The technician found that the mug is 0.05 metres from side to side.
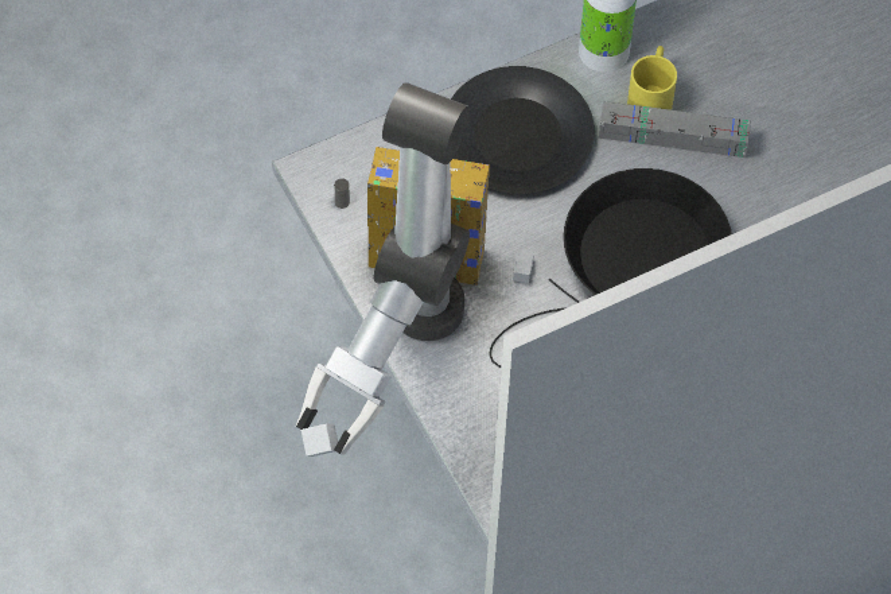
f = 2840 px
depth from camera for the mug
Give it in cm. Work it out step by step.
Actual size: about 5.0 cm, as given
Edge pixels: (632, 73), (676, 79)
Apparent size = sqrt((676 - 632)^2 + (79 - 73)^2) = 44 px
Depth = focal length * actual size / apparent size = 2840 * 5.0 / 44 = 322.7 cm
